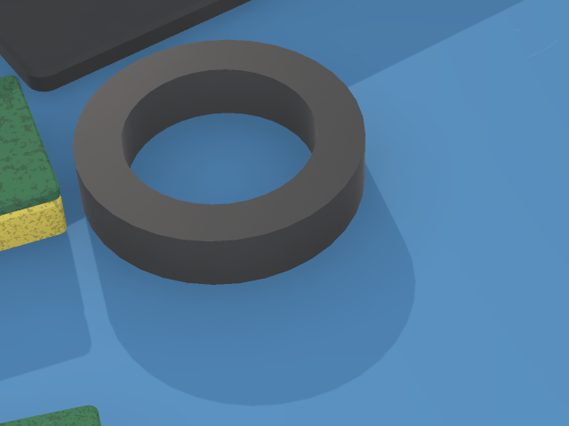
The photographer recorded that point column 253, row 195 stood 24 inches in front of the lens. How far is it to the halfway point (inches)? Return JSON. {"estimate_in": 12}
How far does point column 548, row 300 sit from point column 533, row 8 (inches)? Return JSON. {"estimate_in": 6.8}
